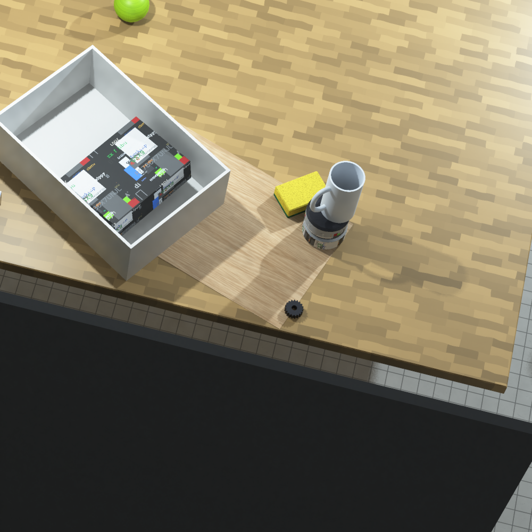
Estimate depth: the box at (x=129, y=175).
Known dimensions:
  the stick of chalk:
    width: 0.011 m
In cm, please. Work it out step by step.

Physical size ≈ 19.9 cm
Edges: (91, 207), (167, 142)
Apparent size = √((167 - 91)² + (207 - 142)²) = 100 px
Focal length ≈ 2050 px
Depth = focal length · physical size / apparent size = 2050 · 19.9 / 100 = 407.9 cm
